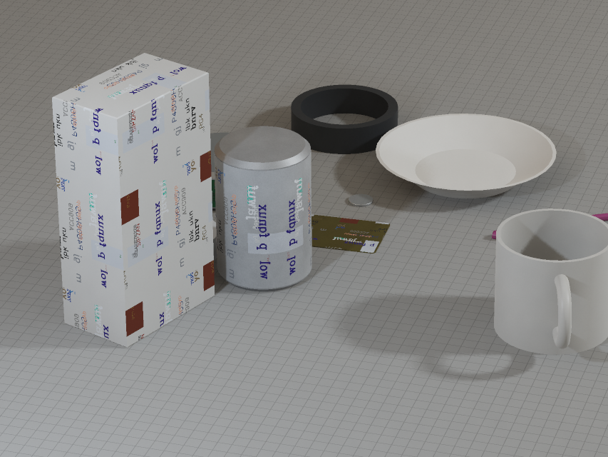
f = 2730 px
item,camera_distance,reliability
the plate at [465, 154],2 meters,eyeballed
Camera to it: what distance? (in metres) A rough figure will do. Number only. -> 2.3
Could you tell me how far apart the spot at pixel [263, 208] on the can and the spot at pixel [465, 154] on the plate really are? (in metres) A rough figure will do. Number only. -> 0.3
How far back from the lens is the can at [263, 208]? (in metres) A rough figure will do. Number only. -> 2.1
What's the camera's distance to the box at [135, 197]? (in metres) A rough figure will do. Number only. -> 2
